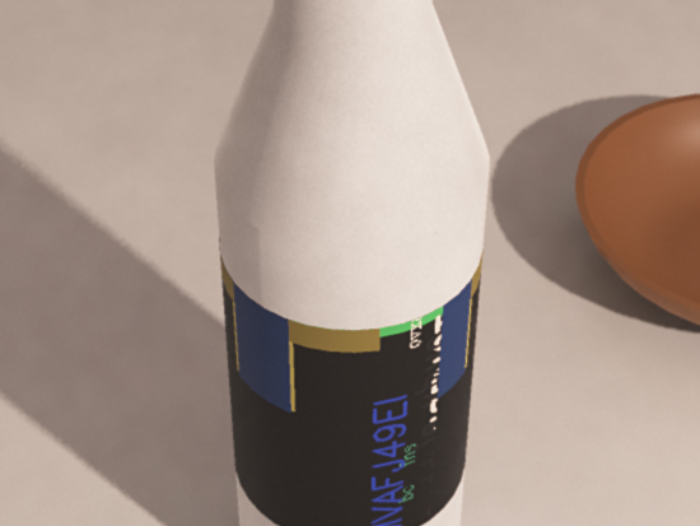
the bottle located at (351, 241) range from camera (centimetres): 32.1
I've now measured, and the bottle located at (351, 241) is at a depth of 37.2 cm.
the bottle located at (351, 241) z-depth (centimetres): 37.2
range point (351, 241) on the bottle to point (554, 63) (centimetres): 35.3
